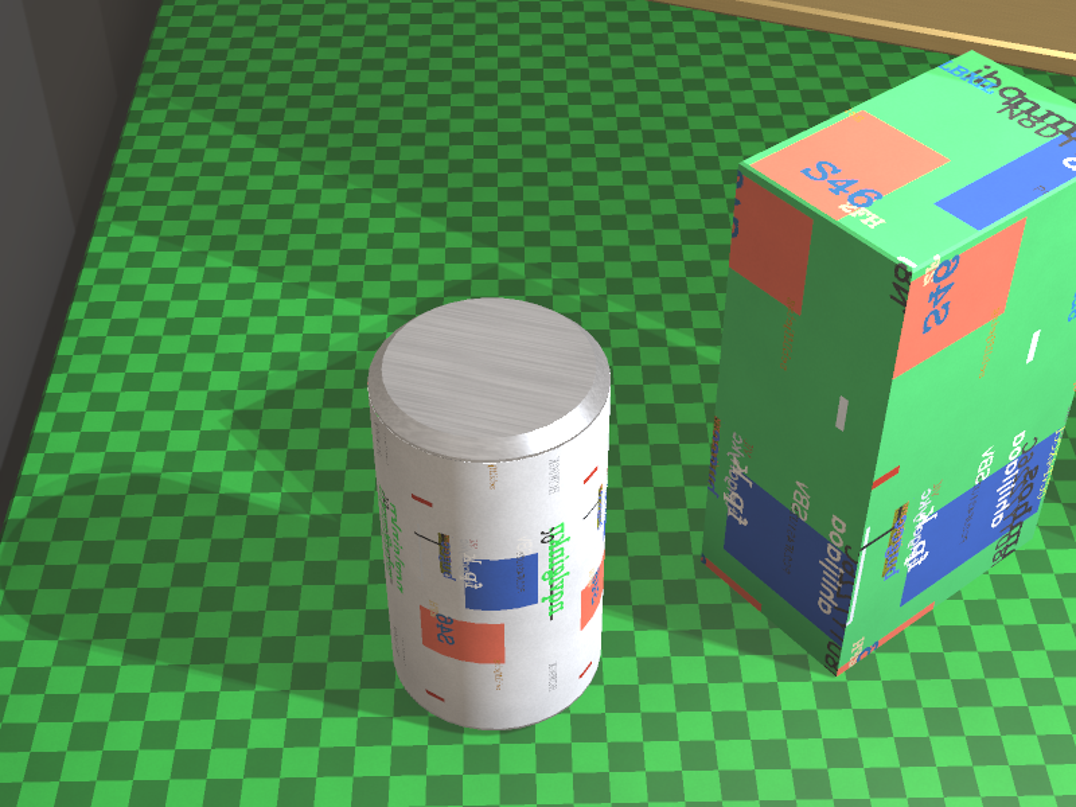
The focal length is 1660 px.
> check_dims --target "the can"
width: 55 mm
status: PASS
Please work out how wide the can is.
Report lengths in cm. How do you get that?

Real span ~ 5.5 cm (as stated)
Answer: 5.5 cm
